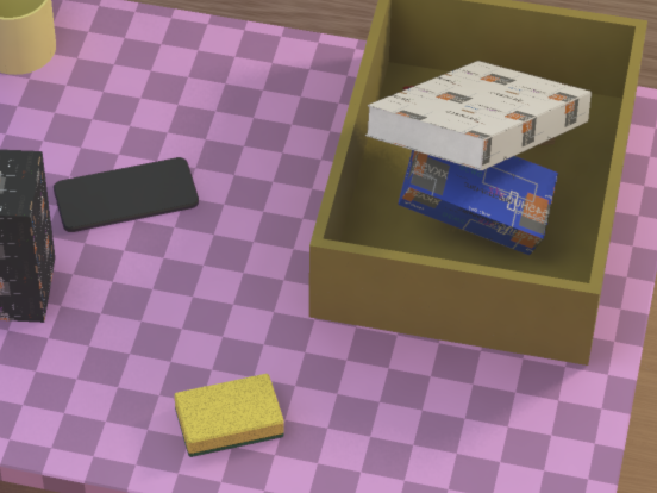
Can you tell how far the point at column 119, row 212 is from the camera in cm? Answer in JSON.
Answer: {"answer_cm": 262}
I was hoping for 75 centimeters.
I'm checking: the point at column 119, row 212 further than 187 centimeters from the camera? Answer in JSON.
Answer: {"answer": true}
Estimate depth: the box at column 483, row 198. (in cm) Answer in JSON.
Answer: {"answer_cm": 253}
